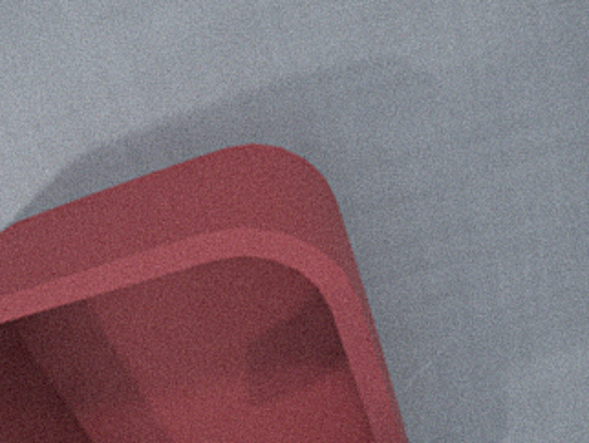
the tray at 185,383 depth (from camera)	0.123 m.
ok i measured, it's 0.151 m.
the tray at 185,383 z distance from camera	0.151 m.
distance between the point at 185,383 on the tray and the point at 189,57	0.084 m.
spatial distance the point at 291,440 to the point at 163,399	0.039 m.
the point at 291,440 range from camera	0.162 m.
